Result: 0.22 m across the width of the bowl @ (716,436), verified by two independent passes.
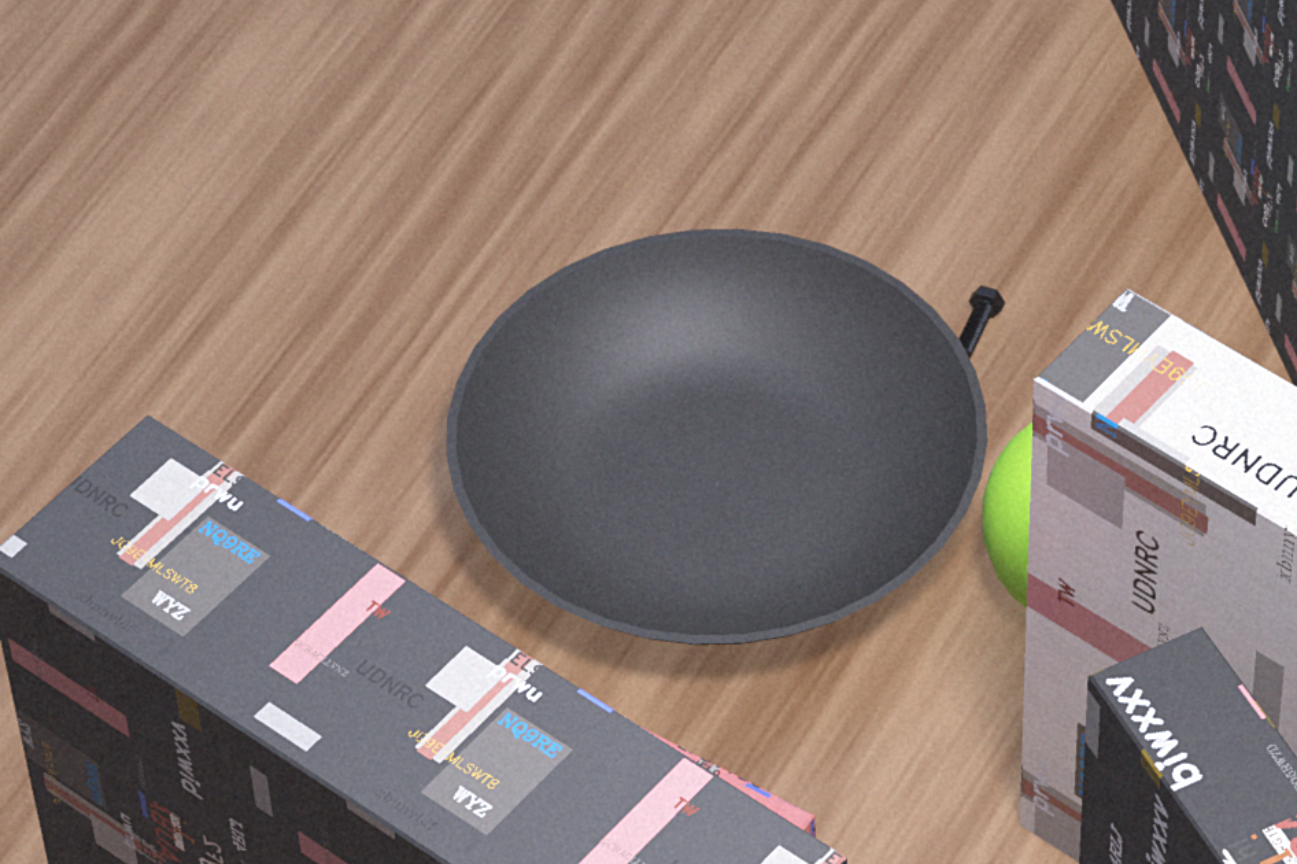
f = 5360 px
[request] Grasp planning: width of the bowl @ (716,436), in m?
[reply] 0.22 m
